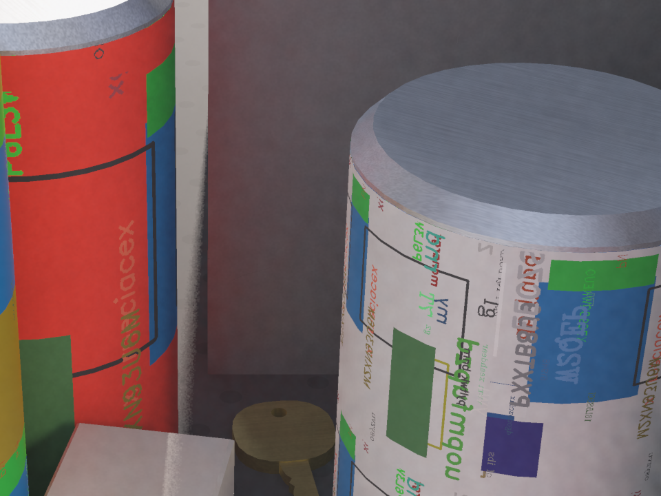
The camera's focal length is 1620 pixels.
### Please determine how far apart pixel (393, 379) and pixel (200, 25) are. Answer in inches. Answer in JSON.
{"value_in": 14.2}

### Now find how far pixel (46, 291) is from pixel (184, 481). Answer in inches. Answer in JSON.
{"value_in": 1.9}

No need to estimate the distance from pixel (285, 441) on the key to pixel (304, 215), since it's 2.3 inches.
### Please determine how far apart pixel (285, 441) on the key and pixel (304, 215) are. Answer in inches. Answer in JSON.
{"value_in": 2.3}

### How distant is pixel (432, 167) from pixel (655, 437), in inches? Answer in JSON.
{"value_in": 2.7}

